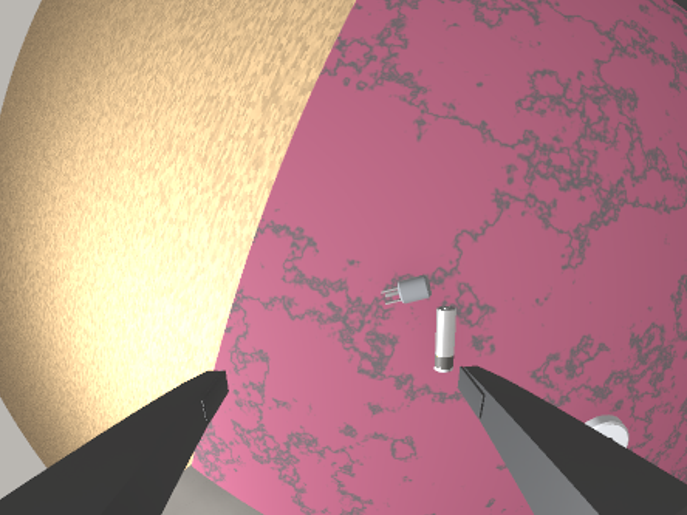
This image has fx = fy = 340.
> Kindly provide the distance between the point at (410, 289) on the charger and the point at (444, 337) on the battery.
6.4 centimetres.
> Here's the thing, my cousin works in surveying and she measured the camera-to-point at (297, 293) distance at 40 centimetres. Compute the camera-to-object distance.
40 centimetres.
